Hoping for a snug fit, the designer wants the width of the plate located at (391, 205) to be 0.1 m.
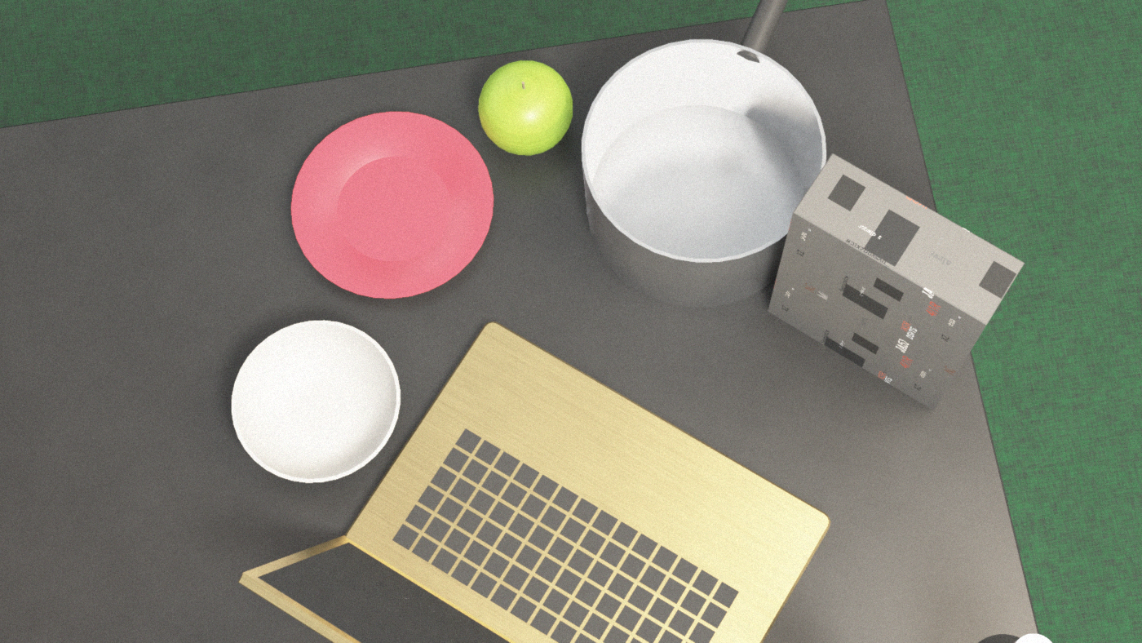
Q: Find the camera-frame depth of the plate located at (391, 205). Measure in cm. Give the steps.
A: Actual size ≈ 17.4 cm
Edges: (322, 274), (461, 135)
Size in pixels = sqrt((461 - 322)^2 + (274 - 135)^2) = 197 px
Focal length ≈ 1770 px
Depth = focal length * actual size / size in pixels = 1770 * 17.4 / 197 = 156.3 cm
